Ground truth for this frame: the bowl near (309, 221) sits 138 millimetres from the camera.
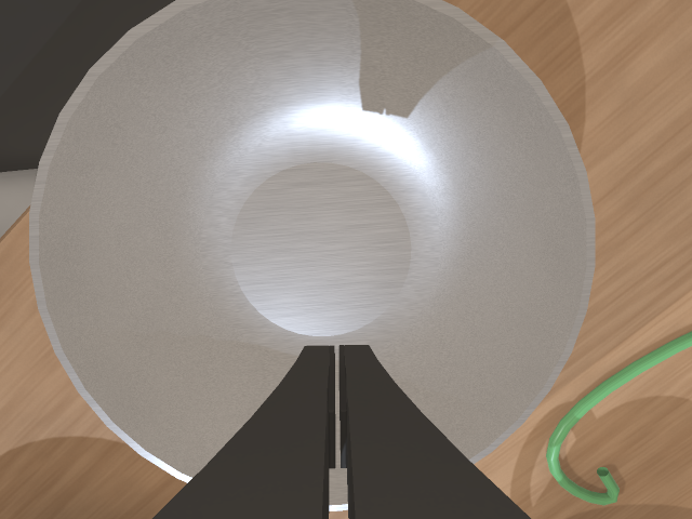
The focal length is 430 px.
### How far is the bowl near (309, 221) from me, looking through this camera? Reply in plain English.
138 millimetres.

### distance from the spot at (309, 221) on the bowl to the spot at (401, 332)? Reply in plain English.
Straight line: 50 millimetres.

